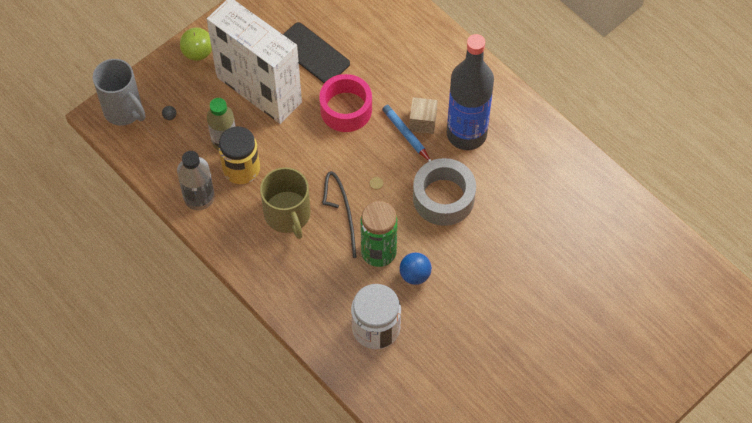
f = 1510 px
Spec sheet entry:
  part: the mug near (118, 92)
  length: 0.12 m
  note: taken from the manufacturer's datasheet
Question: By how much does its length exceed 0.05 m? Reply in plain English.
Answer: Going by the figure you gave, it's 0.07 m.

